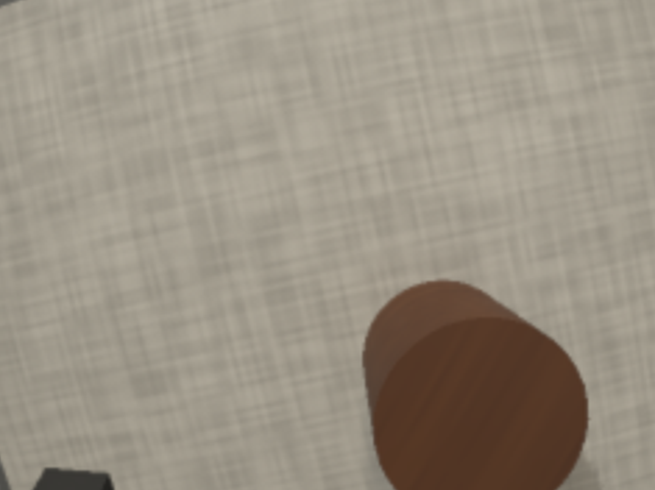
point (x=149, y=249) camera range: 28 cm
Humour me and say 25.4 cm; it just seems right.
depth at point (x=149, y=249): 28 cm
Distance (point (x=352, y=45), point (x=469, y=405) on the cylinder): 14.5 cm
